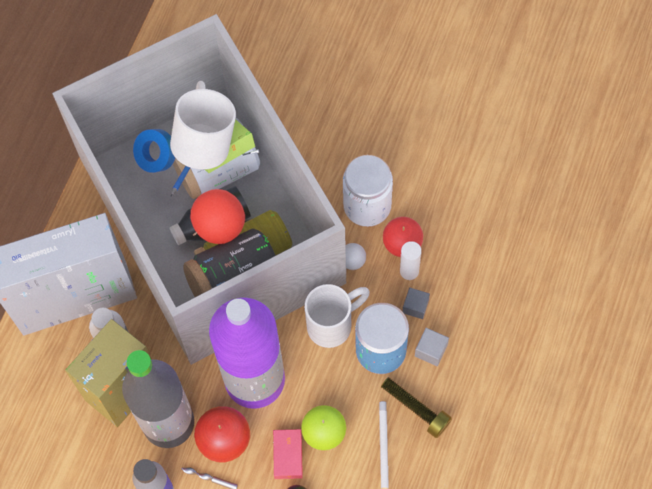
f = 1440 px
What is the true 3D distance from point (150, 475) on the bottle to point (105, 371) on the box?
0.15 m
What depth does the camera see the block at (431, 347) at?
2.07 m
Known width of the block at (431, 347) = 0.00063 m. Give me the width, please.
That 0.00063 m doesn't fit this picture. I'd estimate 0.04 m.
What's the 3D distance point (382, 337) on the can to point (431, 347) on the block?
0.1 m
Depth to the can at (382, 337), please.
2 m
